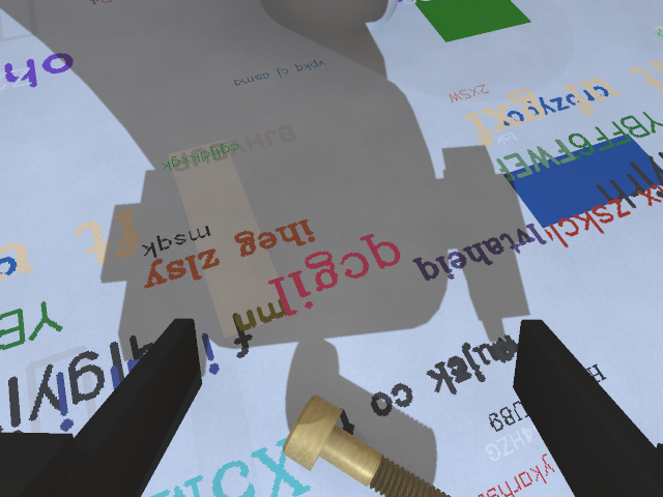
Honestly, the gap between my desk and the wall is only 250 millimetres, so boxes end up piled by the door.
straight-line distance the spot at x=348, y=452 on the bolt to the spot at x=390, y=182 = 88 millimetres
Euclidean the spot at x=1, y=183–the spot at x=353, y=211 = 115 millimetres
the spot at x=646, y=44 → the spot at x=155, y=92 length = 212 millimetres
